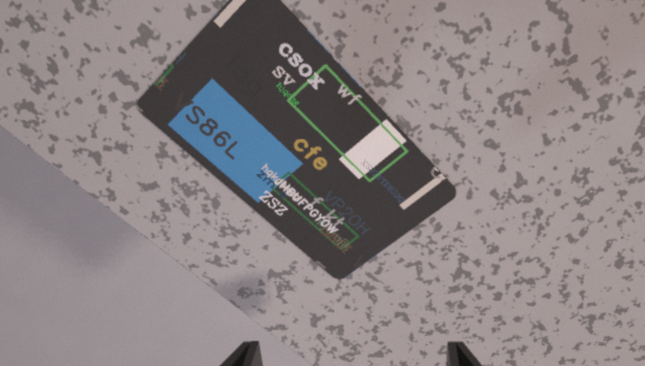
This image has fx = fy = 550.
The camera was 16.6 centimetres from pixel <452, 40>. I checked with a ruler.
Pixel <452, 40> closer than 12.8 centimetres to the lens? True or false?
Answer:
False
